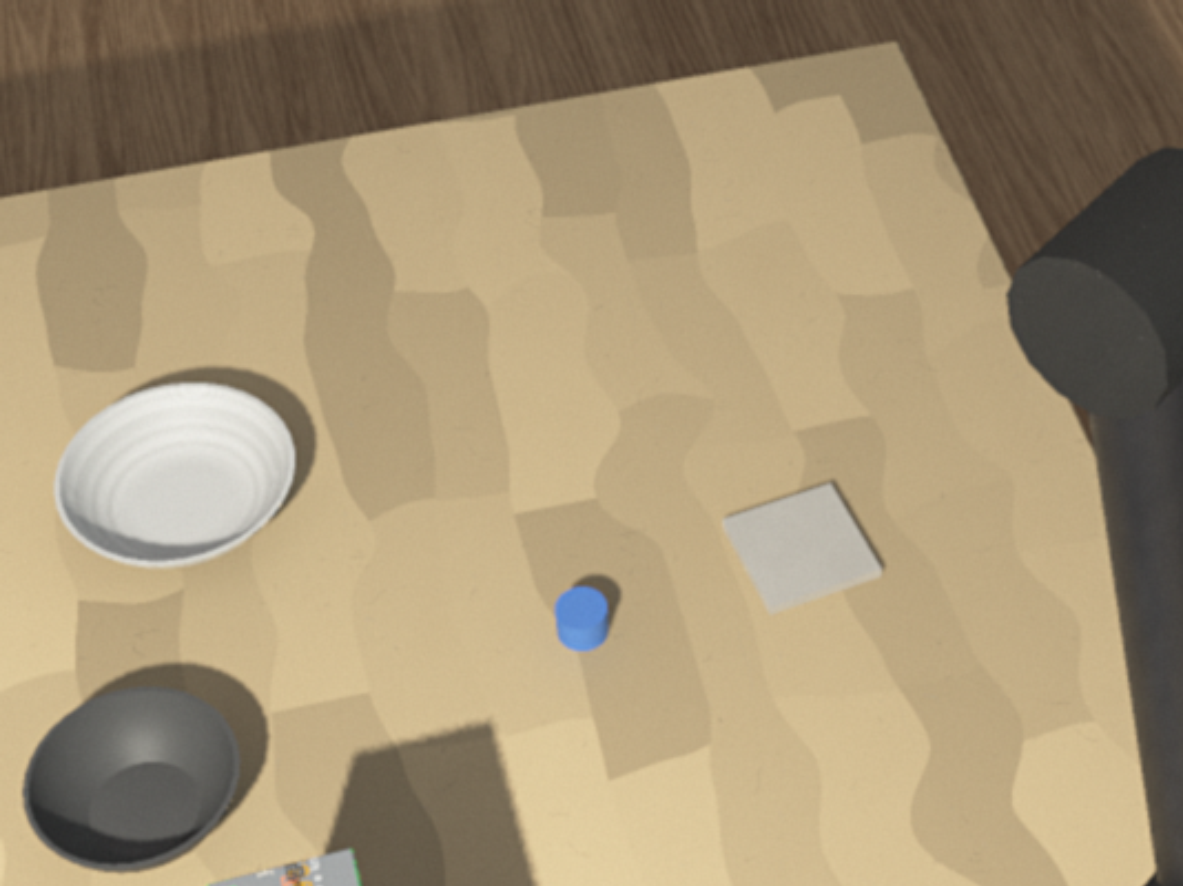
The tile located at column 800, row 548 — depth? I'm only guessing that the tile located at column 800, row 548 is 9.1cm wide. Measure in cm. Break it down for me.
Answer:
Real span ≈ 7.0 cm
Edge pixels: (746, 567), (857, 528)
Apparent span = sqrt((857 - 746)^2 + (567 - 528)^2) = 118 px
Focal length ≈ 2220 px
Depth = focal length * real span / apparent span = 2220 * 7.0 / 118 = 131.7 cm
